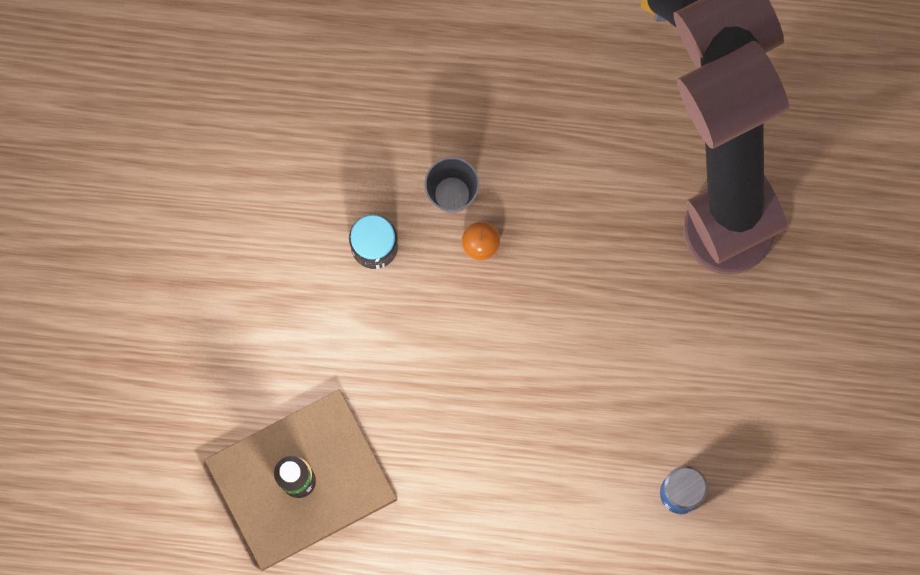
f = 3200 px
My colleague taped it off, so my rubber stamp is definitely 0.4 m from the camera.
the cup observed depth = 5 m.
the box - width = 0.2 m.
